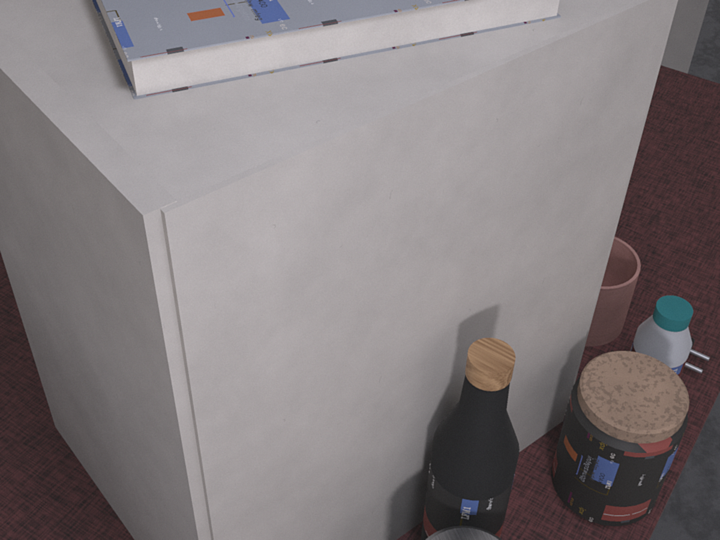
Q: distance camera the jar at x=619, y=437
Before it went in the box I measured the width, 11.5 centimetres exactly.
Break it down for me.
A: True size = 11.5 cm (given)
Endpoints: (565, 417), (673, 460)
Apparent size = √((673 - 565)² + (460 - 417)²) = 116 px
Focal length ≈ 960 px
Distance = focal length · true size / apparent size = 960 · 11.5 / 116 = 95.2 cm
